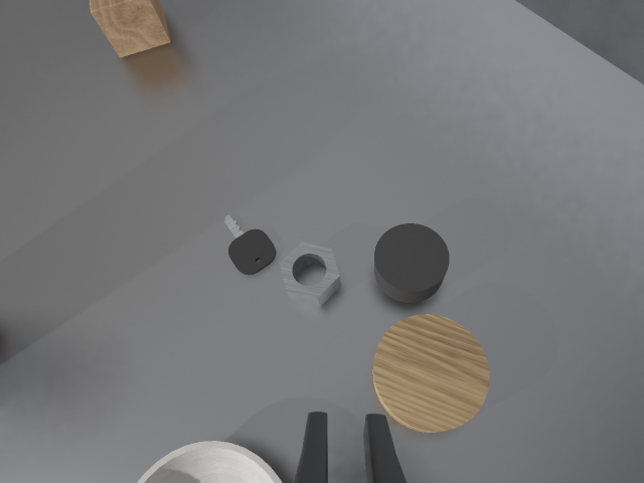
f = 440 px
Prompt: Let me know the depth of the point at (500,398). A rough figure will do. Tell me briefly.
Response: The depth of the point at (500,398) is 0.24 m.

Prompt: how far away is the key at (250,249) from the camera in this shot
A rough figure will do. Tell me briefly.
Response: Seen from the camera, the key at (250,249) lies at a depth of 0.28 m.

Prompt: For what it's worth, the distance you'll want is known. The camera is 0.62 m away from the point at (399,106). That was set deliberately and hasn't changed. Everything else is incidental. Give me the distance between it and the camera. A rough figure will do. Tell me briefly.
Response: The camera is separated from the point at (399,106) by 0.62 m.

